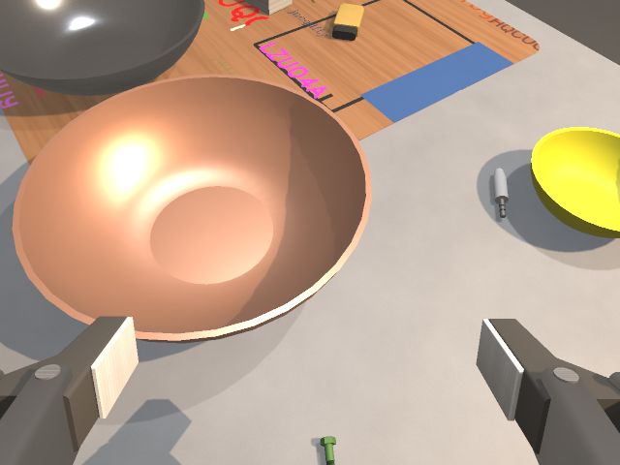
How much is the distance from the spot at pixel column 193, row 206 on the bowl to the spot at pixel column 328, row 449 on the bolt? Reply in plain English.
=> Roughly 161 mm.
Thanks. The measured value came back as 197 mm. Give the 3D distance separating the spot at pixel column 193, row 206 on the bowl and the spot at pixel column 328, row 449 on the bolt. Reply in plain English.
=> Straight line: 197 mm.
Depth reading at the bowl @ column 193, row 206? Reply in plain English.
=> That's 353 mm.
